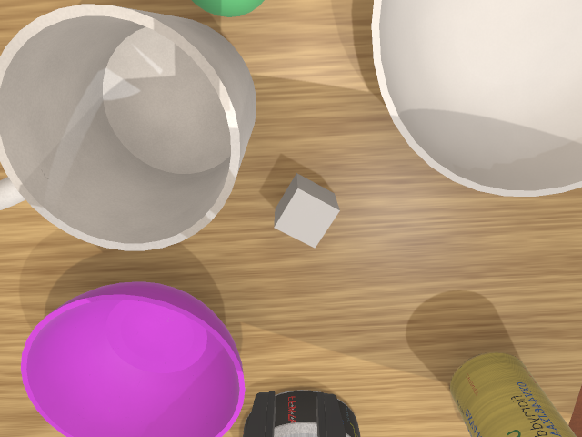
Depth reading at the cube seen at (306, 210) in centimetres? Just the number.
20.9

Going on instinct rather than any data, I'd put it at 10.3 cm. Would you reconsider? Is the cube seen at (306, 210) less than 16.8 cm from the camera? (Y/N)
N

